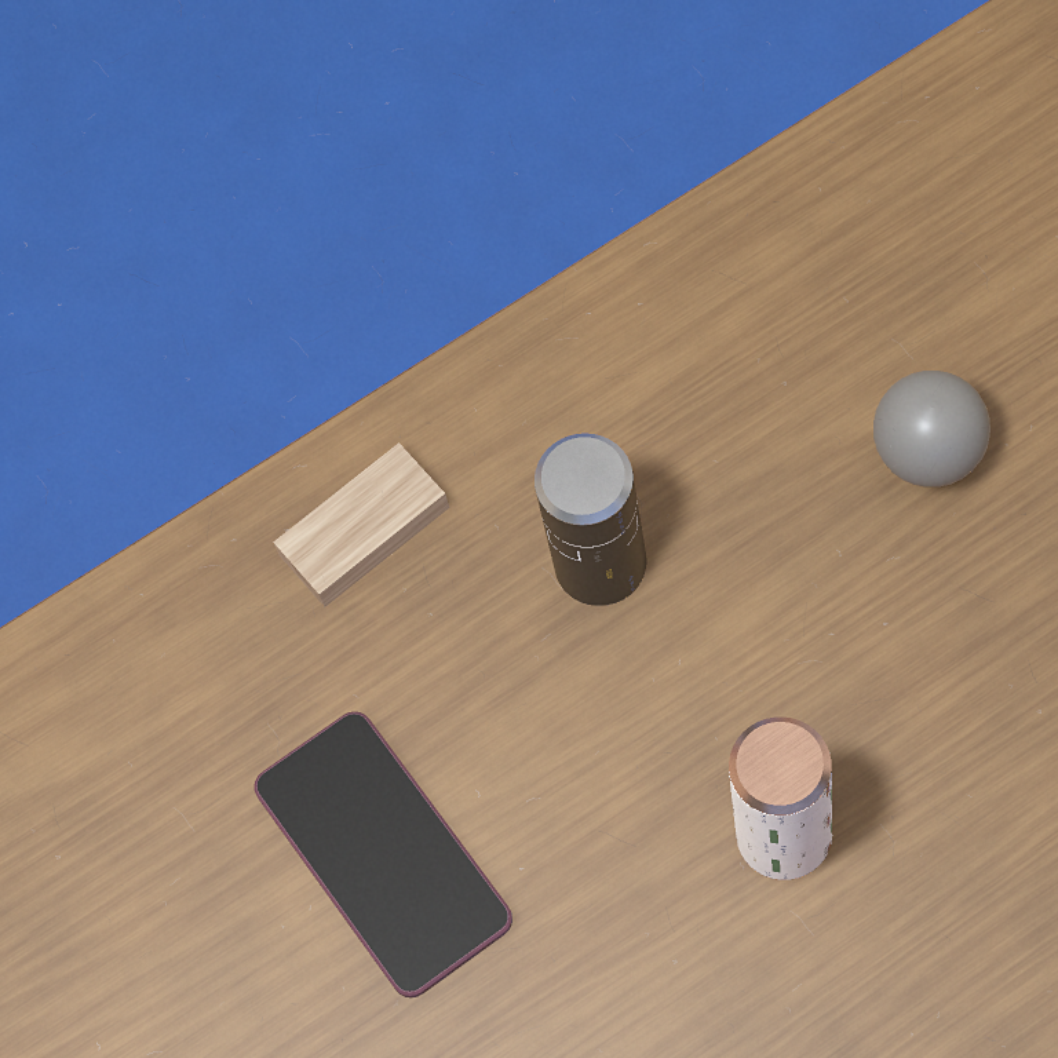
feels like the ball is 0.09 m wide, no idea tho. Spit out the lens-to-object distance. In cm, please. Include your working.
Actual size ~ 6.5 cm
Endpoints: (874, 429), (989, 429)
Size in pixels = 989 - 874 = 115 px
Focal length ~ 3160 px
Depth = focal length * actual size / size in pixels = 3160 * 6.5 / 115 = 178.6 cm
